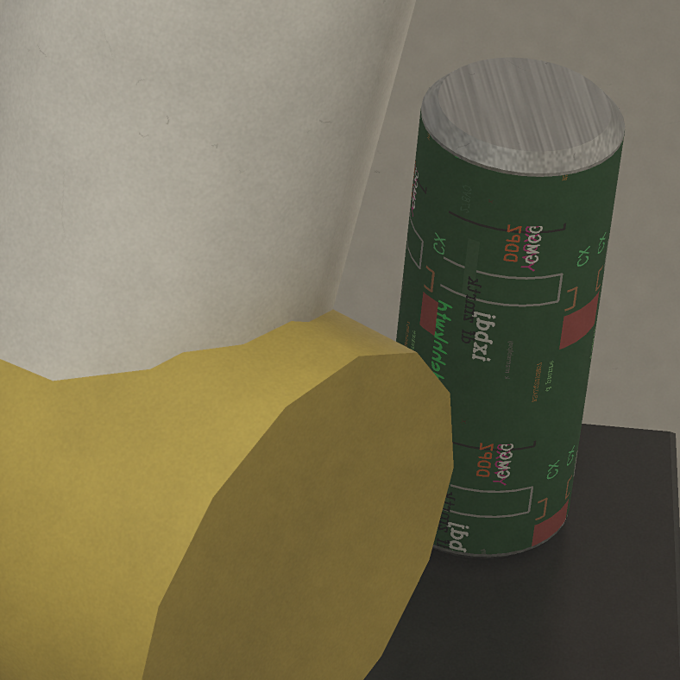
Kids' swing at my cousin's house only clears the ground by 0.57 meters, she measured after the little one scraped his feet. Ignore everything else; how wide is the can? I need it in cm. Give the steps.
Depth ≈ 92.5 cm
Endpoints: (401, 294), (596, 322)
Size in pixels = √((596 − 401)² + (322 − 294)²) = 197 px
Focal length ≈ 3490 px
Physical size = depth × size in pixels / focal length = 92.5 × 197 / 3490 = 5.2 cm
